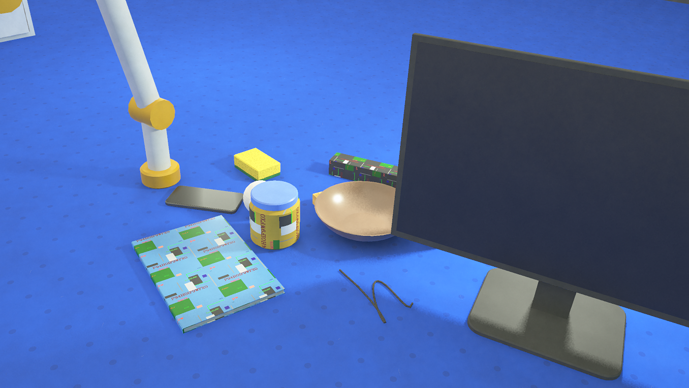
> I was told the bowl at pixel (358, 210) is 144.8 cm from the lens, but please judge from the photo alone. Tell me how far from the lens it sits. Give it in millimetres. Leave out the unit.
1110
